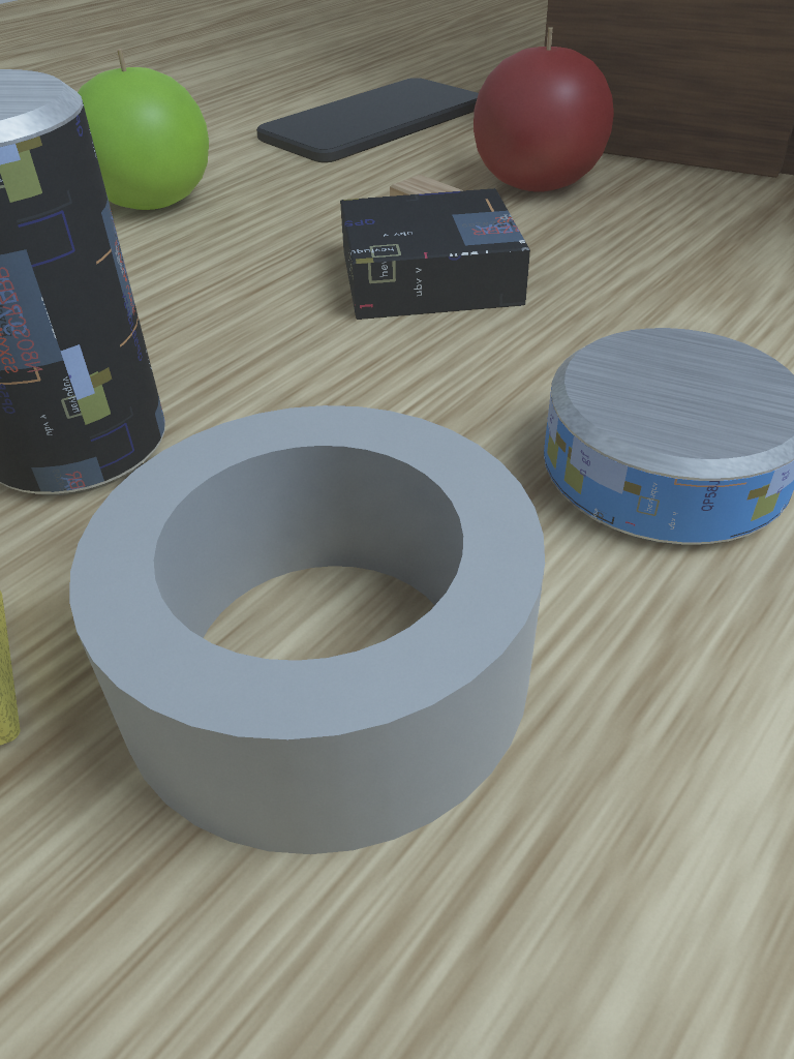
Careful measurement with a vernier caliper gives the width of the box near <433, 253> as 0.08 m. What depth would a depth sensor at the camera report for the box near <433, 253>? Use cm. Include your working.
Actual size ≈ 8.0 cm (given)
Edges: (345, 260), (526, 244)
Size in pixels = √((526 − 345)² + (260 − 244)²) = 182 px
Focal length ≈ 840 px
Distance = focal length × actual size ÷ size in pixels = 840 × 8.0 ÷ 182 = 36.9 cm
